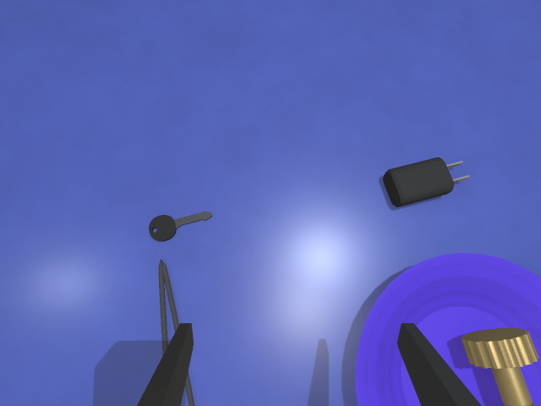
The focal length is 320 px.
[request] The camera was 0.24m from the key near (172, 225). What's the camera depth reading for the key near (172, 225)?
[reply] 0.24m.
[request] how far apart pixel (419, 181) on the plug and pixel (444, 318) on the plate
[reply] ~0.099m.
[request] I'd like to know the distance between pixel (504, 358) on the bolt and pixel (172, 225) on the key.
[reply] ~0.229m.
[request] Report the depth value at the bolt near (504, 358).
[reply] ~0.186m.
